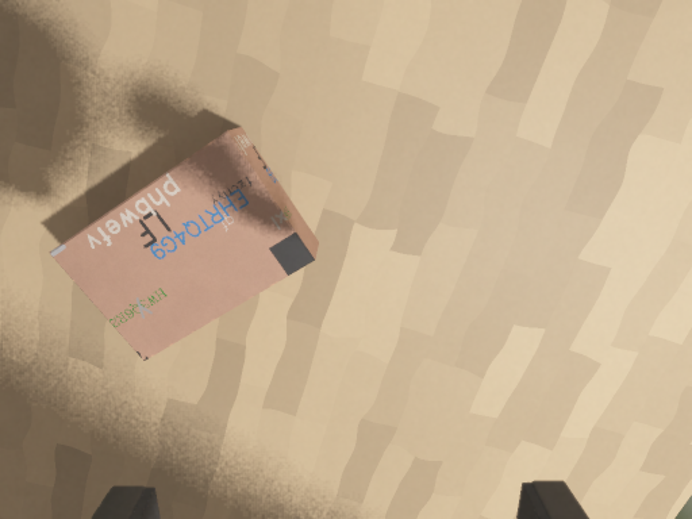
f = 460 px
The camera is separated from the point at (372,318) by 23 centimeters.
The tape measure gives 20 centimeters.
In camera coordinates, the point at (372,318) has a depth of 20 centimeters.
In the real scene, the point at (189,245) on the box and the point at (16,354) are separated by 11 centimeters, point to point.
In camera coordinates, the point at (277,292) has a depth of 20 centimeters.
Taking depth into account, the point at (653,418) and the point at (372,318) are 14 centimeters apart.
